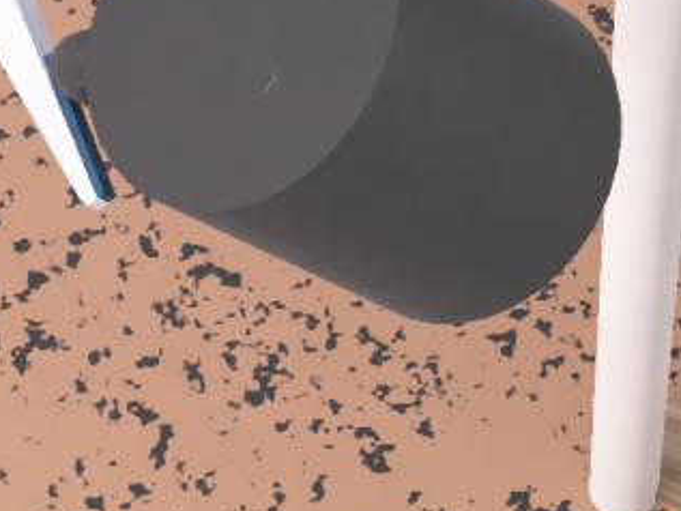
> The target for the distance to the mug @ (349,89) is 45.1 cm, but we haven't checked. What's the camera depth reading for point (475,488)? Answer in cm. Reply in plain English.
Its depth is about 101.6 cm.
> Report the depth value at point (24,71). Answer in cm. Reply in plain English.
It's 69.2 cm away.
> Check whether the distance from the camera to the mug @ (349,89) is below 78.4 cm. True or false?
True
